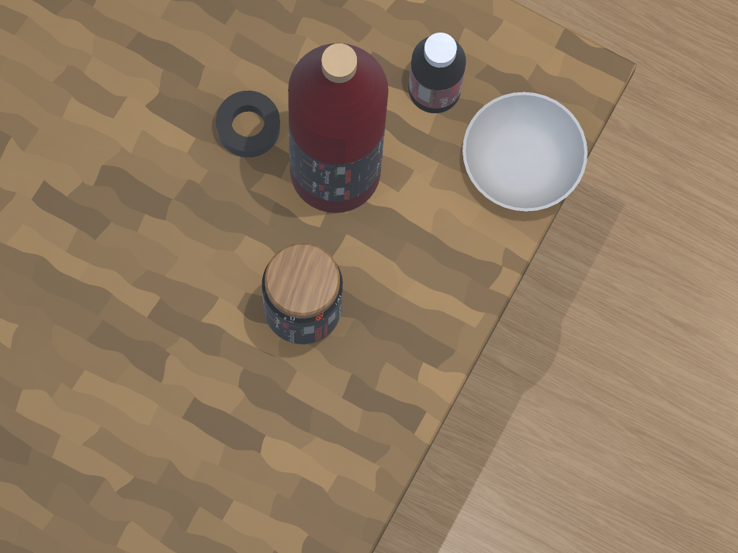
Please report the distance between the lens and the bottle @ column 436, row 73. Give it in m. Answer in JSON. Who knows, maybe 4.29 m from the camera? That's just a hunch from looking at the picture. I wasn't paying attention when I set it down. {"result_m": 2.39}
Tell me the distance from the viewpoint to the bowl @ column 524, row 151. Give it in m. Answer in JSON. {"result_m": 2.47}
